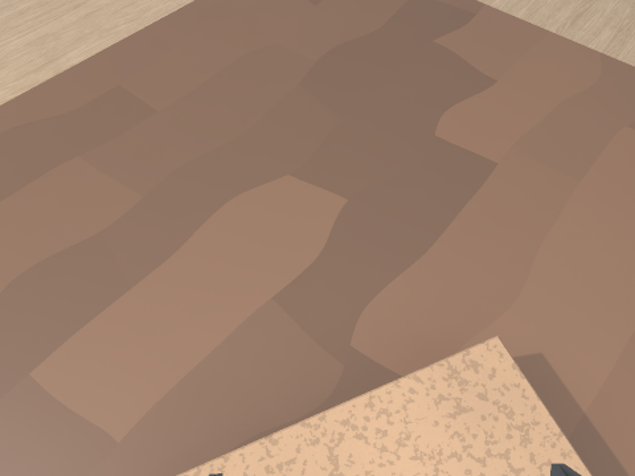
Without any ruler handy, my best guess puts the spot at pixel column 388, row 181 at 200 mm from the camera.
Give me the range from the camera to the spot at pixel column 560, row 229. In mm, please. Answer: 229
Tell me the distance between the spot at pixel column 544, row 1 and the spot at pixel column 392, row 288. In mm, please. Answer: 1939
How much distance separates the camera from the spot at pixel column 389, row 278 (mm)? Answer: 216
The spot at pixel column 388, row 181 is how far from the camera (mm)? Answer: 246
